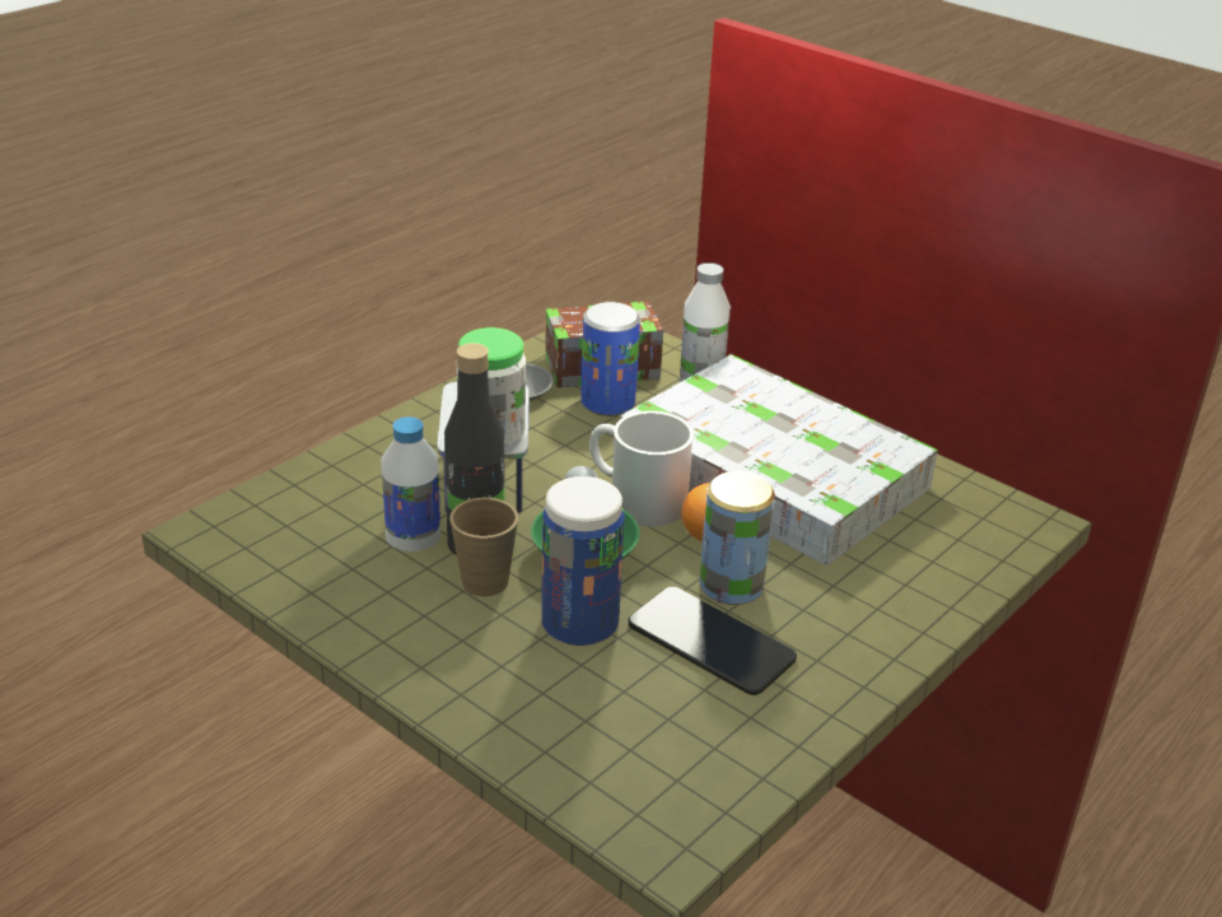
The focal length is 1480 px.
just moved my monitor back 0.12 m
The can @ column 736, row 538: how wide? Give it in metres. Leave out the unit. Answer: 0.06
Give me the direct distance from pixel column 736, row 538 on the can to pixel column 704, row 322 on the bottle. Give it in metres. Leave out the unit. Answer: 0.4
